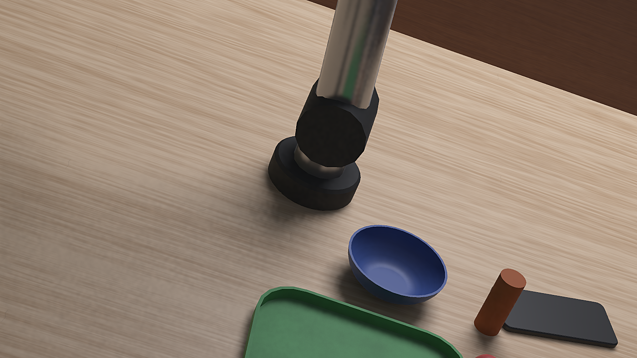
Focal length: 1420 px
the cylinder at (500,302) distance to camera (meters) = 1.67
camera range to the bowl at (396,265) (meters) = 1.74
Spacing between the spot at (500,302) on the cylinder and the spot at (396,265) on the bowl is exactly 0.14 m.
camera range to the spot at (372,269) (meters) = 1.69
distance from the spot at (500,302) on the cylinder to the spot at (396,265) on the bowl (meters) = 0.14
